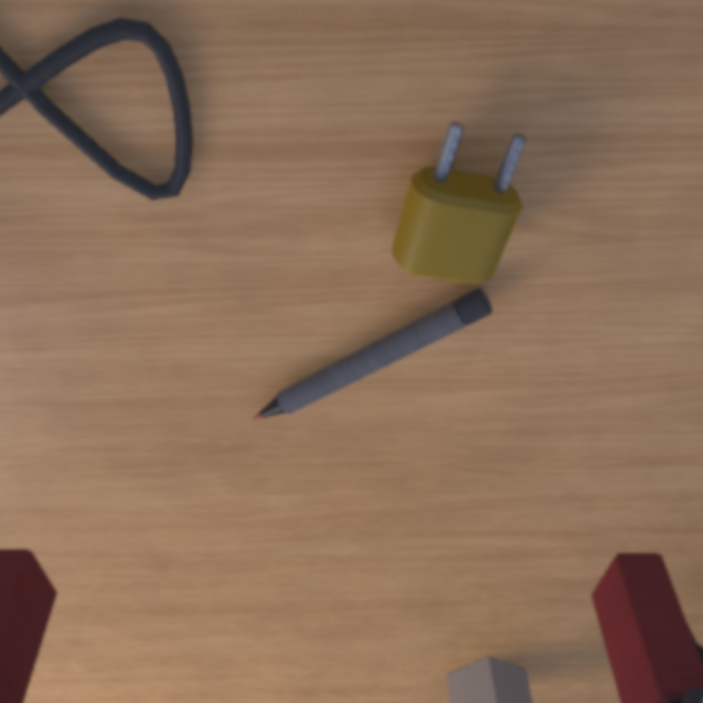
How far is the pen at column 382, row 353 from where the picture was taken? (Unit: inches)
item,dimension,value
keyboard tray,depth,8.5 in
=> 10 in
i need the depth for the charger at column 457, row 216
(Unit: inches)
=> 8 in
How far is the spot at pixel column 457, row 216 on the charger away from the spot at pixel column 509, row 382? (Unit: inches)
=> 3.9 in
